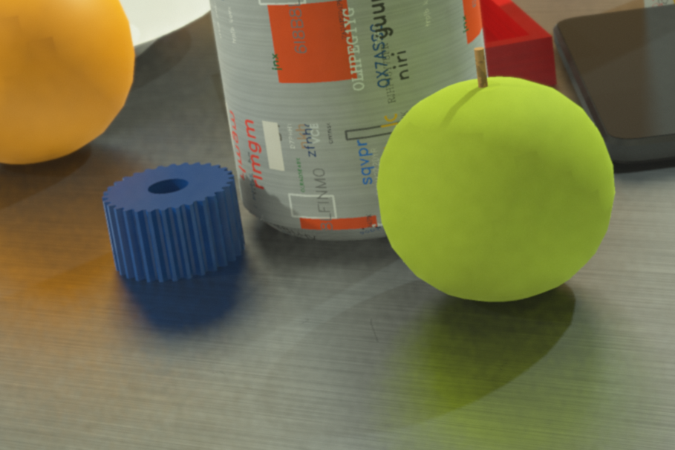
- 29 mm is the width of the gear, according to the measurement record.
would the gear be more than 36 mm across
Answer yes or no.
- No
